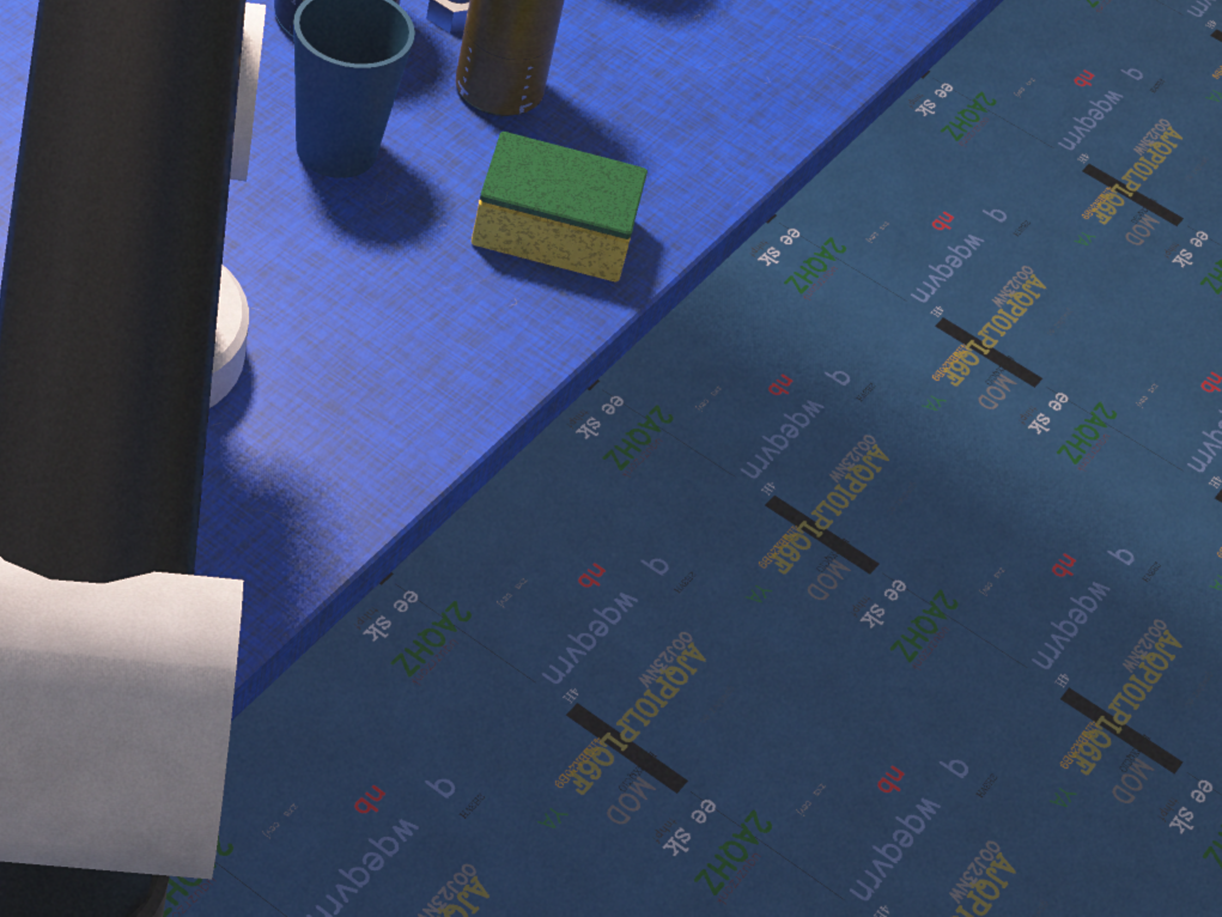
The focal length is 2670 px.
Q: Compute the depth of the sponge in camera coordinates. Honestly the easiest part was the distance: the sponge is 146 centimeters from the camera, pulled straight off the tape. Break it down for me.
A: Depth ≈ 146.0 cm (from the question)
Answer: 146.0 cm
